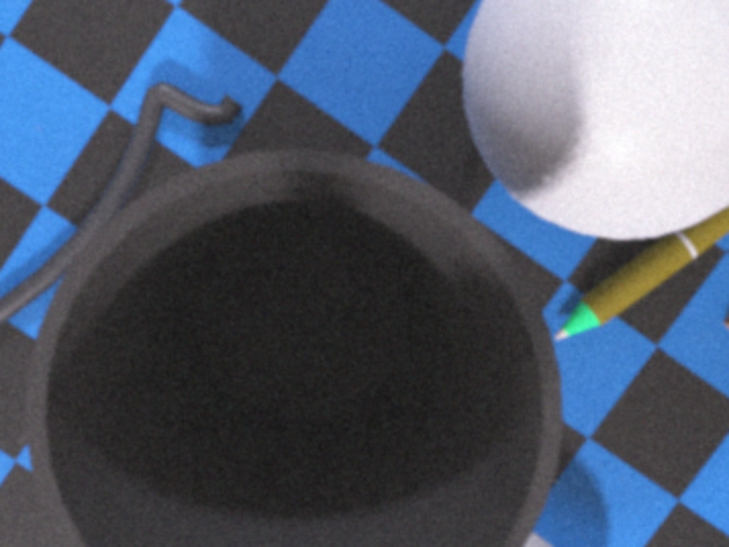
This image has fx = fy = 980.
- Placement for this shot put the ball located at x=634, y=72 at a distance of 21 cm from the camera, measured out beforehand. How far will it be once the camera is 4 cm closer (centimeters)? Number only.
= 17
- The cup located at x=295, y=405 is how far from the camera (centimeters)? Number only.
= 29.2
